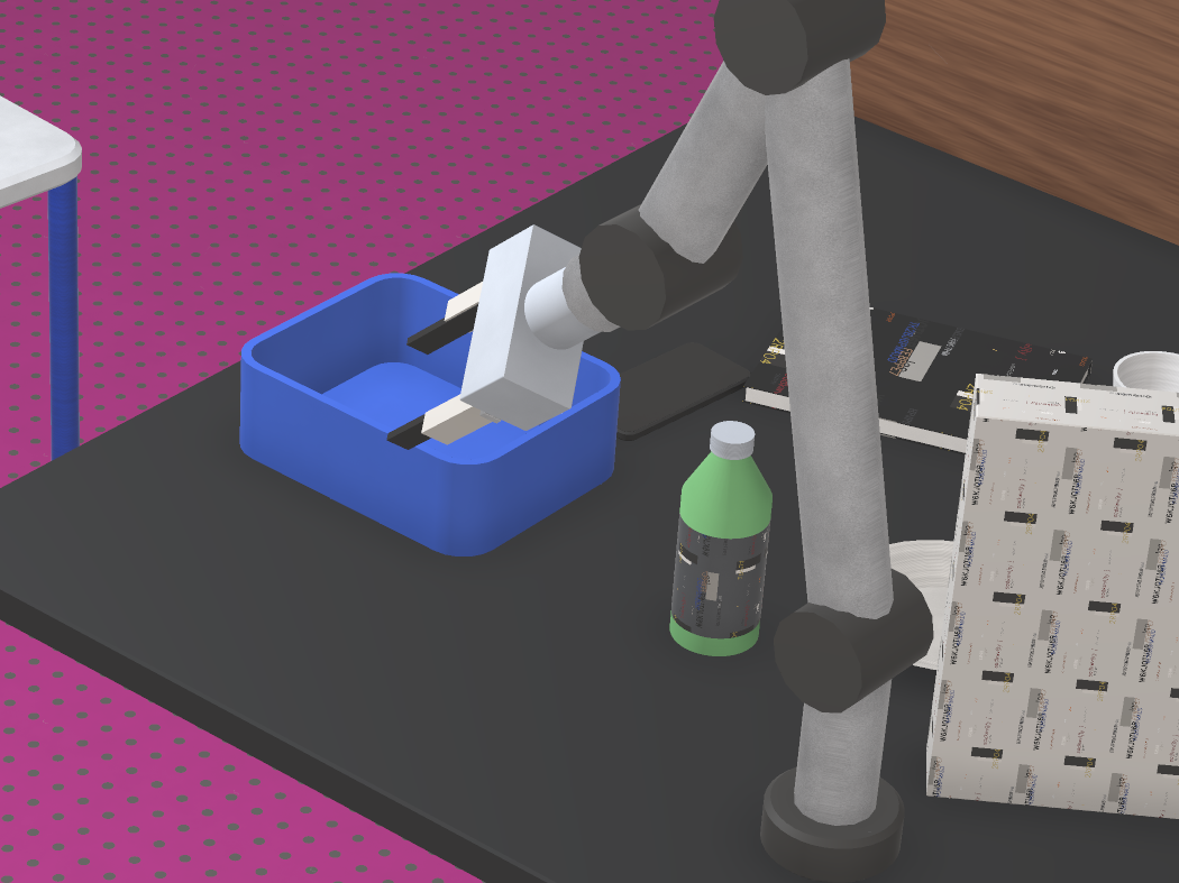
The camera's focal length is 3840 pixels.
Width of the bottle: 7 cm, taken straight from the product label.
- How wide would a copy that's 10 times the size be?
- It works out to 70 cm.
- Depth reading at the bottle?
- 302 cm from the camera.
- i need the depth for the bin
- 337 cm.
